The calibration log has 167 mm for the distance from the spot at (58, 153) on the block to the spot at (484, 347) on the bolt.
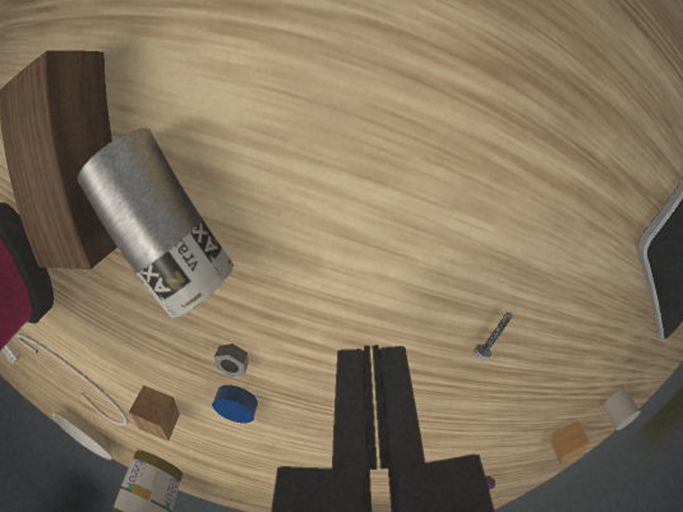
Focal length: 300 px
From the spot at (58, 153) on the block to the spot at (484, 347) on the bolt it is 167 mm.
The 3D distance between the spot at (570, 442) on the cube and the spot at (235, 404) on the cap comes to 239 mm.
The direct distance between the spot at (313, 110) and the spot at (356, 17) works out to 30 mm.
